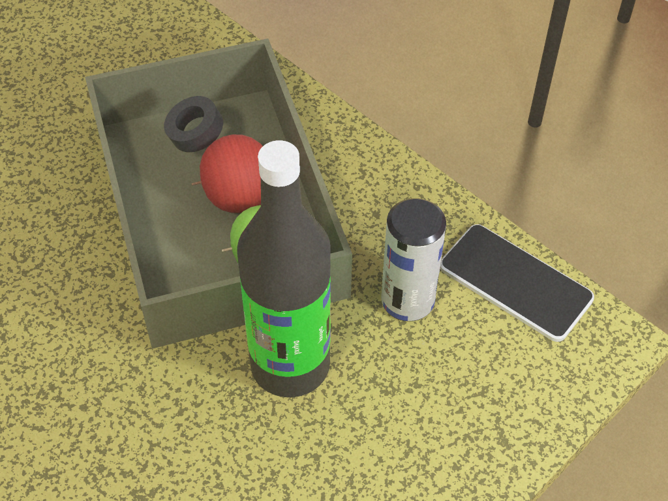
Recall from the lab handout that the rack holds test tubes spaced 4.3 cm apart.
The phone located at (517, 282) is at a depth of 108.7 cm.
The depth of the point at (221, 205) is 110.4 cm.
